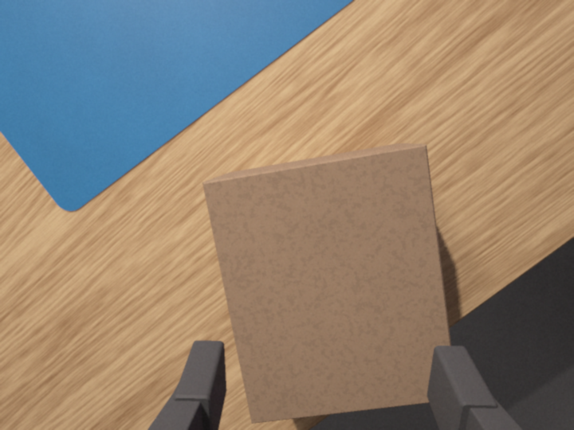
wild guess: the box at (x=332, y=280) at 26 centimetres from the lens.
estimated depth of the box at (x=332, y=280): 21 centimetres
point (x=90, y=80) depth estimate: 27 centimetres
